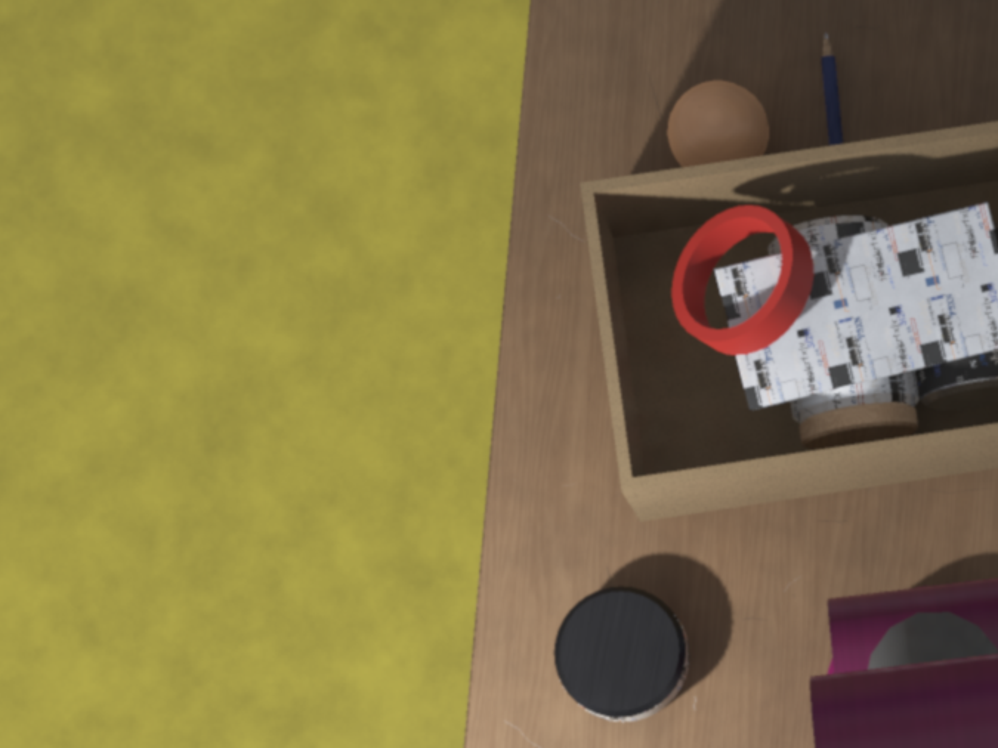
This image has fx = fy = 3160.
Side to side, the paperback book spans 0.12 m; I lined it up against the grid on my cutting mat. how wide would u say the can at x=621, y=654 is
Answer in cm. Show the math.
Distance from the camera ≈ 203.0 cm
Endpoints: (555, 654), (688, 654)
Size in pixels = 688 - 555 = 133 px
Real size = distance from the camera × size in pixels / focal length = 203.0 × 133 / 3160 = 8.5 cm
